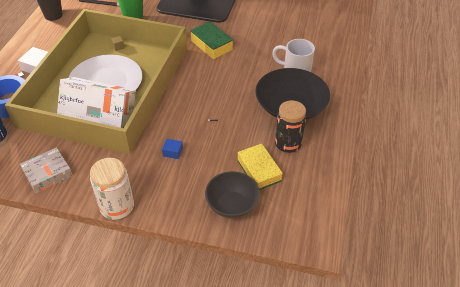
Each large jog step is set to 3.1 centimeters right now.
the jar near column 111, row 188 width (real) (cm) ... 7
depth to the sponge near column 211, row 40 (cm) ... 143.2
